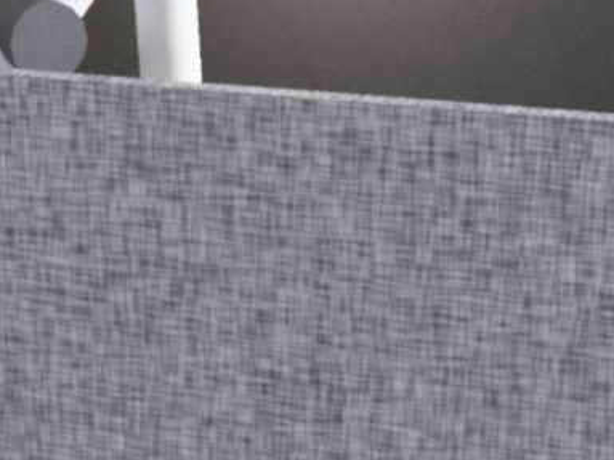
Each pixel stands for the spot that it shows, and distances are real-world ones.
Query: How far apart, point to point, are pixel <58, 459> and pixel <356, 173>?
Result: 33cm
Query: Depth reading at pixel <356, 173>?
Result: 116.3cm
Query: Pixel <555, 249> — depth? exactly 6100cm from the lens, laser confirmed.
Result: I think there's been a mix-up: it looks like 114.3cm, not 6100cm.
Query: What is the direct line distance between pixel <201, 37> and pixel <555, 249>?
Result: 119.7cm
